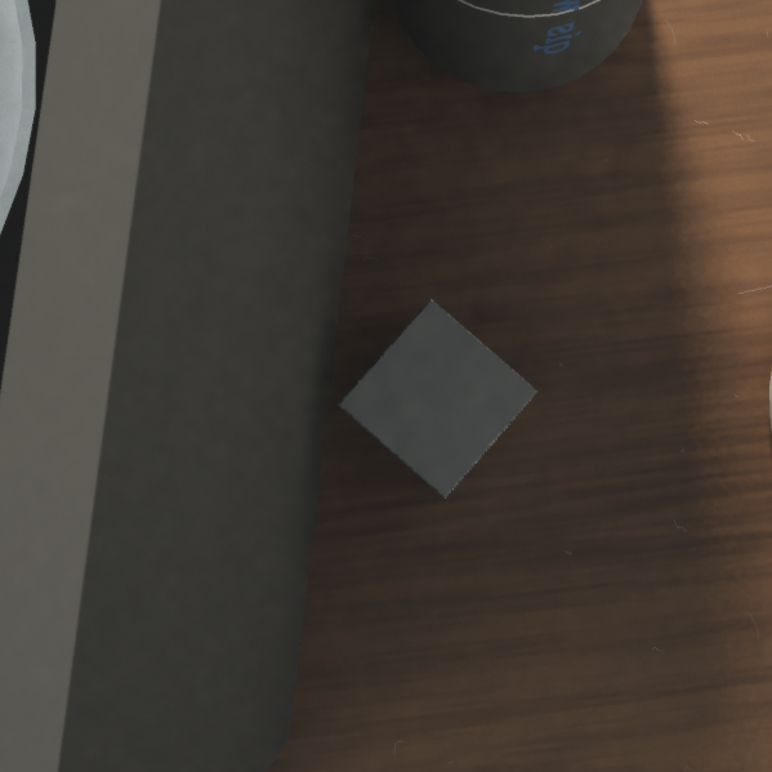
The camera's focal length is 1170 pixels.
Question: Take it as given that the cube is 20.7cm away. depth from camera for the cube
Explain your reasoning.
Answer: Depth ≈ 20.7 cm (as stated)
So the depth is 20.7 cm.
